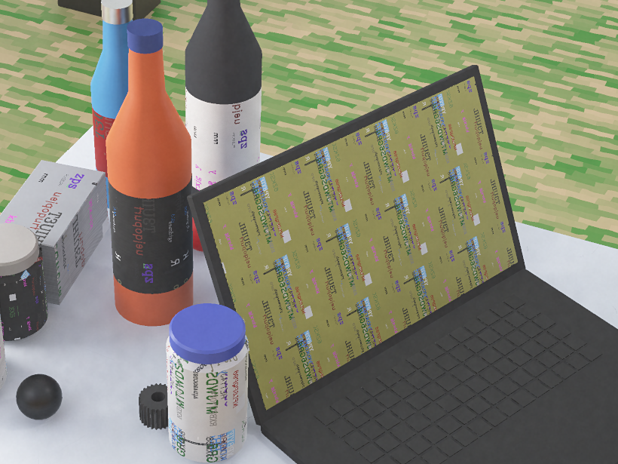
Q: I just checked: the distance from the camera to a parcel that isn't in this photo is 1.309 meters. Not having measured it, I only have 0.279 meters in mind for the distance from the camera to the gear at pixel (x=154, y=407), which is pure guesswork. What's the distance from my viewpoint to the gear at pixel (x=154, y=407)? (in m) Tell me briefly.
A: 1.226 meters.
